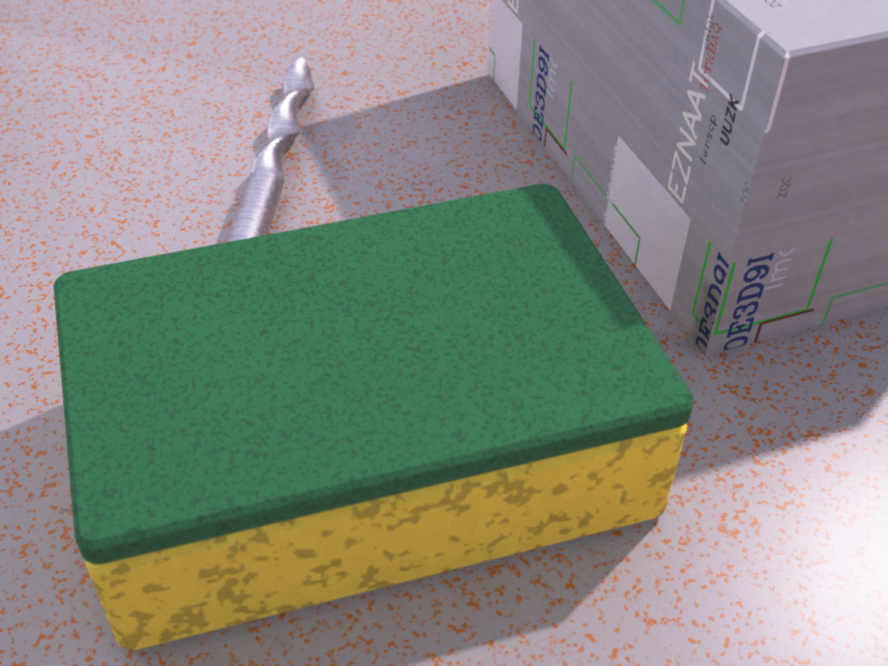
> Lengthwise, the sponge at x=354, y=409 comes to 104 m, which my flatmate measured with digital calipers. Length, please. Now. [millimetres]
I think there's been a mix-up: it looks like 104 mm, not 104 m.
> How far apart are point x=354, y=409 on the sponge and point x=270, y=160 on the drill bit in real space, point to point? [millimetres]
Approx. 118 mm.
